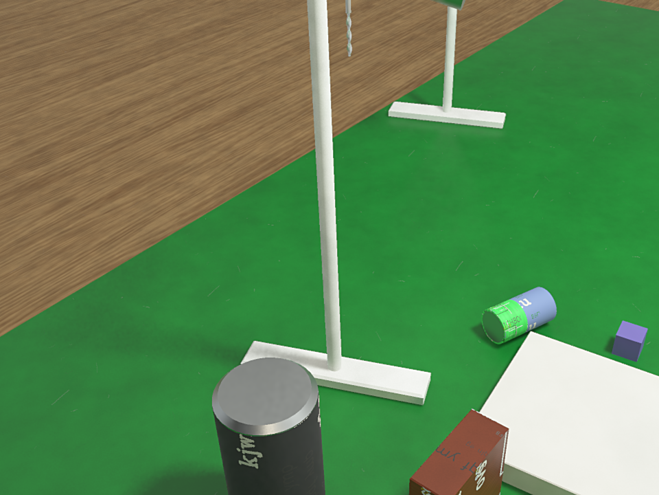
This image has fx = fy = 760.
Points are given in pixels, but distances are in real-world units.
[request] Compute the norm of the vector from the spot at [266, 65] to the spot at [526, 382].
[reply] 2.45 metres
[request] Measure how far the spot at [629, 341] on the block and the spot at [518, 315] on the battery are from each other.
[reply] 0.097 metres
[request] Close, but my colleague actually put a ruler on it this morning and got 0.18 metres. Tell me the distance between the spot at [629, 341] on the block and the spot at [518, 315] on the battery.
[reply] 0.18 metres
